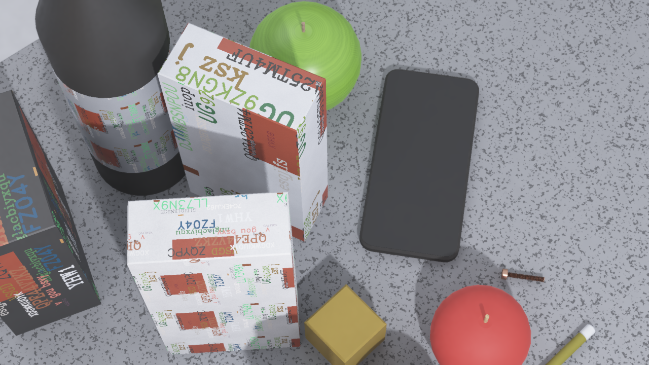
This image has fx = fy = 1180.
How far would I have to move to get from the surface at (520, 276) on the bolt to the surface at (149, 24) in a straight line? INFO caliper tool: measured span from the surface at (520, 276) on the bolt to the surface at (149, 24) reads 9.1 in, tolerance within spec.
9.1 in
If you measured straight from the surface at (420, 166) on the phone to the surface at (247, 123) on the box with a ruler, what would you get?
5.6 in
